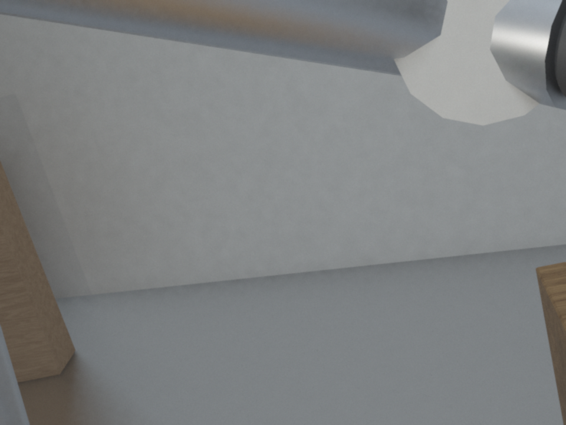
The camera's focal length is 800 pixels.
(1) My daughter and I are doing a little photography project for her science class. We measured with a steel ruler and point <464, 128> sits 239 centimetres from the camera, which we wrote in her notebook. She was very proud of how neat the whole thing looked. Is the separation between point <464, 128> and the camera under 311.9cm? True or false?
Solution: true
